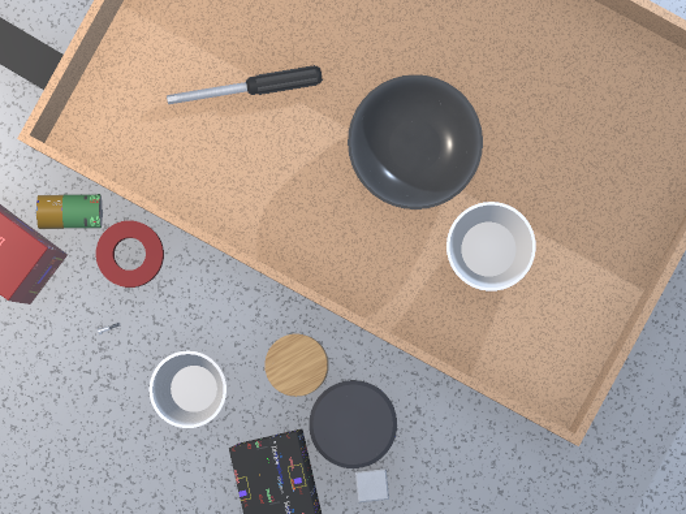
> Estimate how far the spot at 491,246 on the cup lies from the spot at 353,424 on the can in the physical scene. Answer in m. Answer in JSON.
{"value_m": 0.22}
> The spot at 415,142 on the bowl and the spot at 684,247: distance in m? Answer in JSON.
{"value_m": 0.3}
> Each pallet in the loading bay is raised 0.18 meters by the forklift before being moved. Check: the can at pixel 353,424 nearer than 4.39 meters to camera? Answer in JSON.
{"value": true}
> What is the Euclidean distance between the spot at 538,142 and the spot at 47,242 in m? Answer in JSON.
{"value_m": 0.49}
